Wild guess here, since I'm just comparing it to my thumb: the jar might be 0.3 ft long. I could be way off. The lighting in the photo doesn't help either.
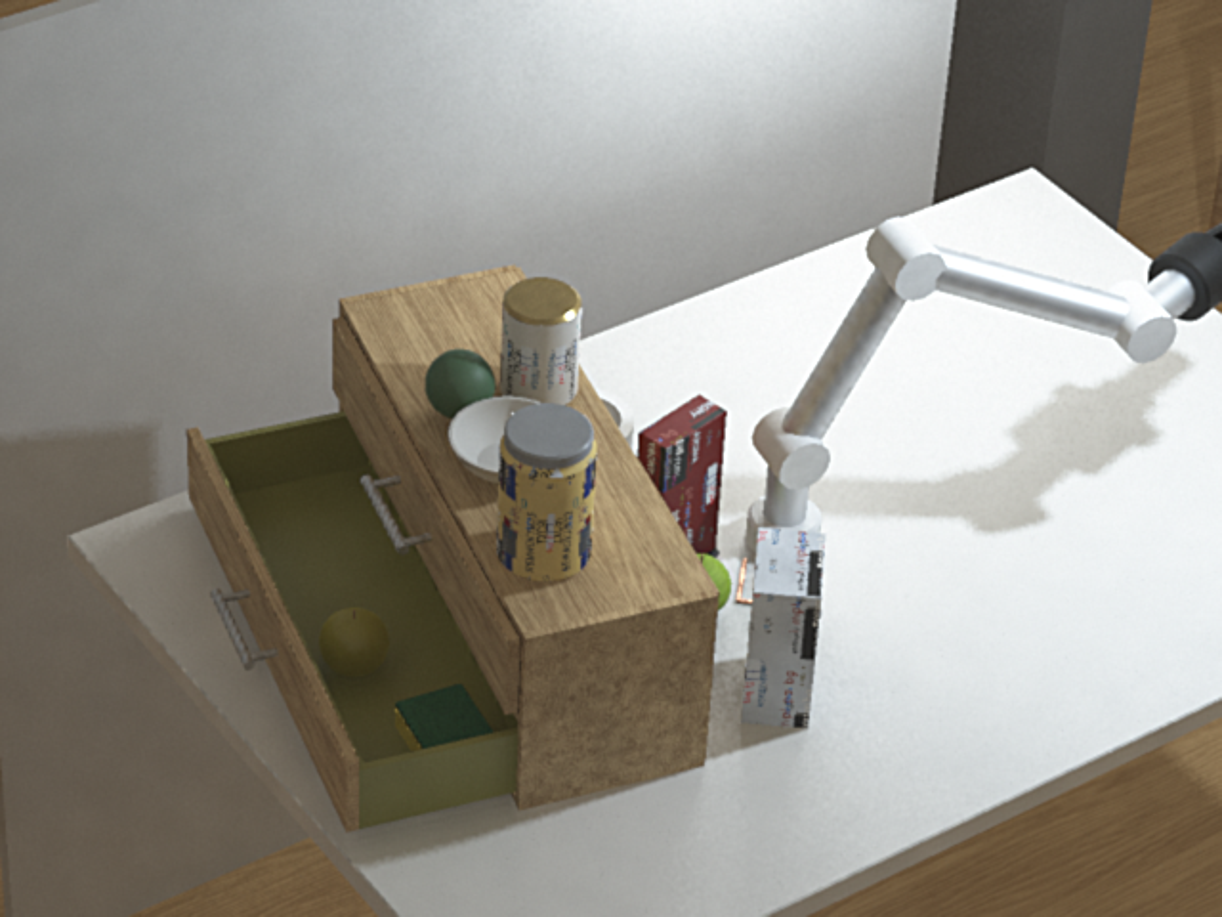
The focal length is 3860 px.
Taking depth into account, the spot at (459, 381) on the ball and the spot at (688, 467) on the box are 0.9 ft apart.
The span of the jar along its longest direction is 0.5 ft.
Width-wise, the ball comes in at 0.2 ft.
